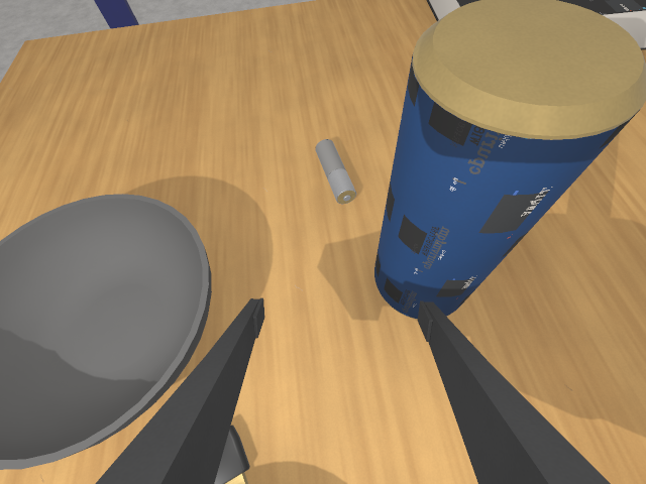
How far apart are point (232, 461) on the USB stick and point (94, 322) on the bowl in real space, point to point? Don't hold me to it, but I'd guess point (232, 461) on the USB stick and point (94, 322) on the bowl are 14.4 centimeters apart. About 11.1 centimeters.
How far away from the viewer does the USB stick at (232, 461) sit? About 14.5 centimeters.
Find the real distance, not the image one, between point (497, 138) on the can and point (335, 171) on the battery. About 15.3 centimeters.
